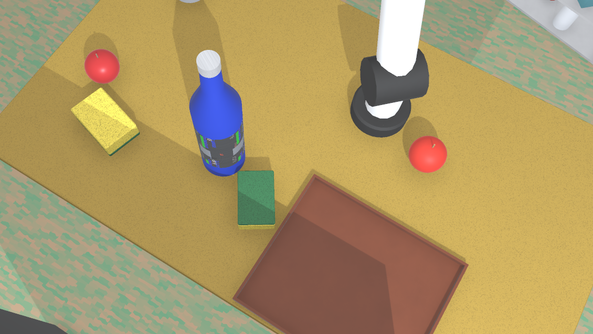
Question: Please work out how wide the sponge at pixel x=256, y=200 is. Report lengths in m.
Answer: 0.06

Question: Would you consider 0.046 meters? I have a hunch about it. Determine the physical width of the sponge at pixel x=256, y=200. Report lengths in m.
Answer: 0.06

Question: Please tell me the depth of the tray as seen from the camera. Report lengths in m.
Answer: 0.877

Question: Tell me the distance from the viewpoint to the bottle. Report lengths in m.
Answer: 0.754

